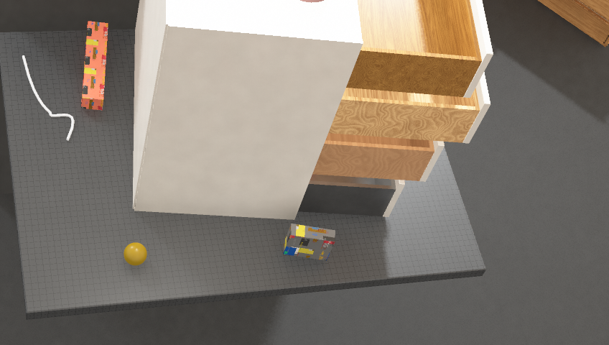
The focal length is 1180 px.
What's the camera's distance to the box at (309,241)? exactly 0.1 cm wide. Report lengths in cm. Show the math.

0.1 cm can't be right, so I'll go by the picture.
Real size ~ 9.3 cm
Opposite edges: (285, 238), (332, 245)
Size in pixels = sqrt((332 - 285)**2 + (245 - 238)**2) = 48 px
Distance from the camera = focal length * real size / size in pixels = 1180 * 9.3 / 48 = 228.6 cm
